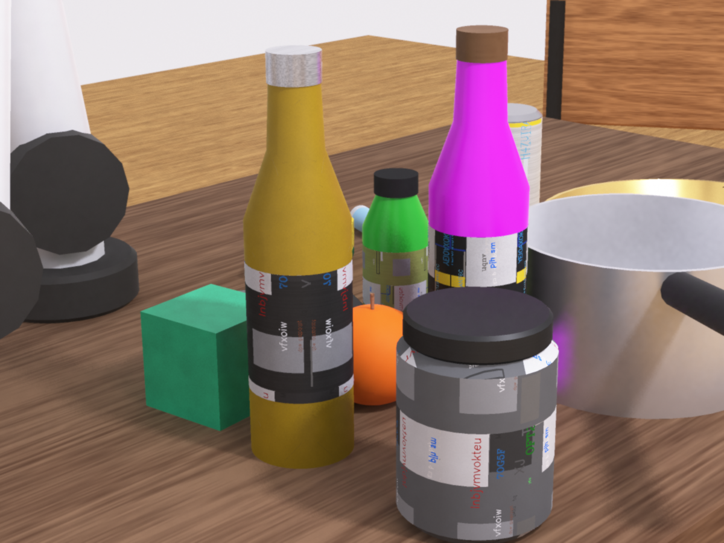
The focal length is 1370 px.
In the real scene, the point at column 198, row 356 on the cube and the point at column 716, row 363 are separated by 31.1 centimetres, point to point.
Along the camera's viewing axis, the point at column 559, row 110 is 250.7 centimetres out.
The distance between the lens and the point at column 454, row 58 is 655 centimetres.
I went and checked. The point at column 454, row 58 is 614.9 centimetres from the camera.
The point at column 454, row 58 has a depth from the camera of 614.9 centimetres.
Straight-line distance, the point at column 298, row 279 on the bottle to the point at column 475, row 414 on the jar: 12.4 centimetres.
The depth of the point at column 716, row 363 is 77.6 centimetres.
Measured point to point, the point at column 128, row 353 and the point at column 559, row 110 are 158.8 centimetres apart.
